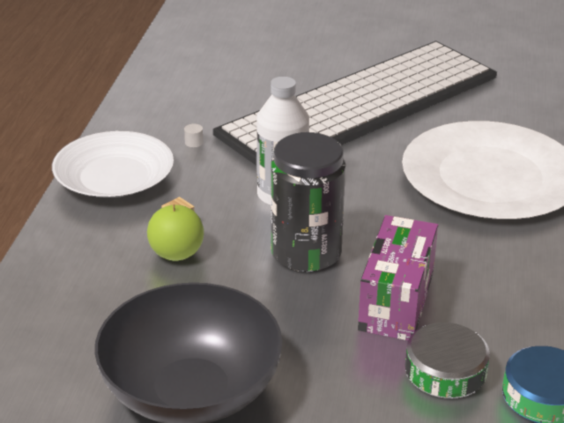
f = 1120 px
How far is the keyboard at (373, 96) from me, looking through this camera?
~161.3cm

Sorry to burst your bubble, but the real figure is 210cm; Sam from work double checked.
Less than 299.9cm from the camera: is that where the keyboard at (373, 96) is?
Yes

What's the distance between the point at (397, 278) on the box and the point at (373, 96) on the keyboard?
~63.8cm

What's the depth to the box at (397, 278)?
~154.1cm

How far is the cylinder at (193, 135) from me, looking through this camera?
~197.7cm

